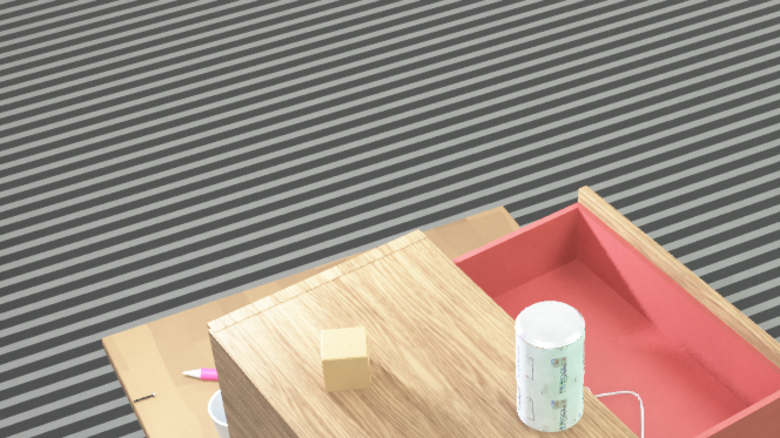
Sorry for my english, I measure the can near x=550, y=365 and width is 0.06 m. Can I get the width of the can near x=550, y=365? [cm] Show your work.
Real span = 6.0 cm (given)
There's nothing to calculate: the width is 6.0 cm.
